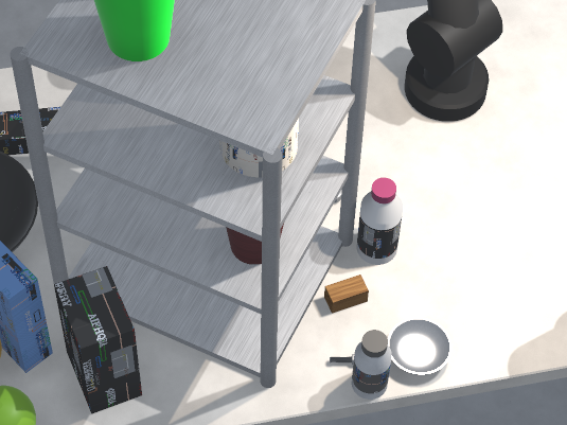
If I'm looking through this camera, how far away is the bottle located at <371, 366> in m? That's 1.87 m.
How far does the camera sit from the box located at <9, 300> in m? Looks like 1.8 m.
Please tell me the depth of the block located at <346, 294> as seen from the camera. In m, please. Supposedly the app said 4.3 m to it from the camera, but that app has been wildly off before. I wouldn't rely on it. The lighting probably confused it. Looks like 1.98 m.
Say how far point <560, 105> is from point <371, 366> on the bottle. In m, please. I get 0.53 m.
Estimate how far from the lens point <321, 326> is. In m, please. Close to 1.99 m.
